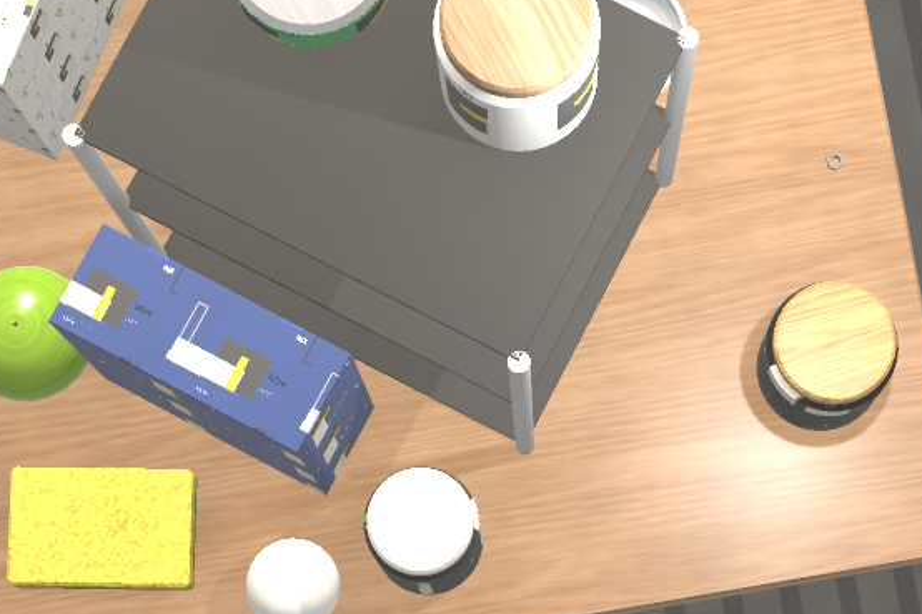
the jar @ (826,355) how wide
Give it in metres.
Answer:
0.07
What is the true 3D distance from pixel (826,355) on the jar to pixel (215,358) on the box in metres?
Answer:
0.36
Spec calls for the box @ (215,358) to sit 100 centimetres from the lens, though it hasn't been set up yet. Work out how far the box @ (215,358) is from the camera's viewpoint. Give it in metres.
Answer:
1.72
